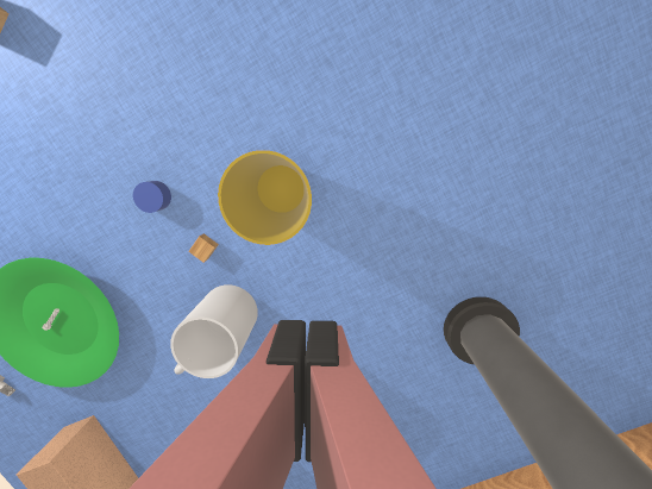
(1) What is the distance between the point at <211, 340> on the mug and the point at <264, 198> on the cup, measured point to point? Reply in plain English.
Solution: ~203 mm
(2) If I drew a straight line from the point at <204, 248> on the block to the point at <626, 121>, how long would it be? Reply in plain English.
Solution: I'd say 515 mm.
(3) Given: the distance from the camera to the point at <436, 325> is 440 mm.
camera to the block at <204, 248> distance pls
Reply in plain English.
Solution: 405 mm.
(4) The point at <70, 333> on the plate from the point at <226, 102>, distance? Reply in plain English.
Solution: Straight line: 395 mm.
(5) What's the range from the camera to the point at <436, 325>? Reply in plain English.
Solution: 440 mm.
